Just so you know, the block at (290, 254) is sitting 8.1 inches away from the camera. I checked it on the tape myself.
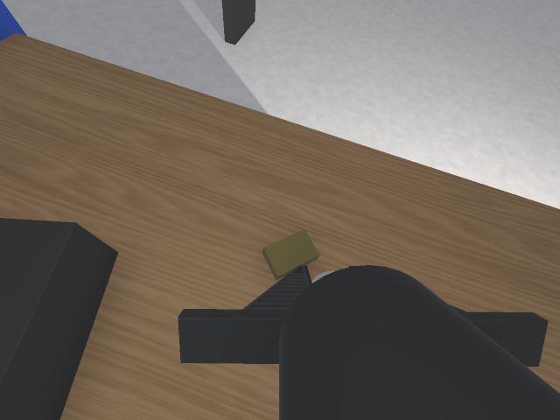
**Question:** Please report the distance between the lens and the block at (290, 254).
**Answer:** 8.1 inches

